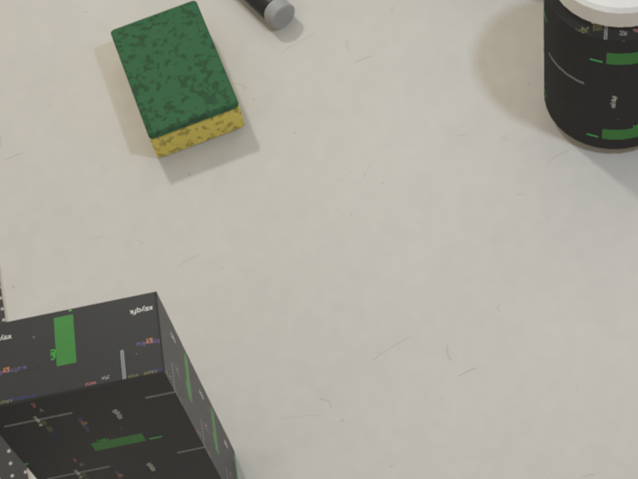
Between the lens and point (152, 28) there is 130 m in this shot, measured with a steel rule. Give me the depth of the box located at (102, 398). roughly 0.609 m
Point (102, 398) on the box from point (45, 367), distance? roughly 0.027 m
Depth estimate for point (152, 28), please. I think there's been a mix-up: it looks like 0.895 m, not 130 m.
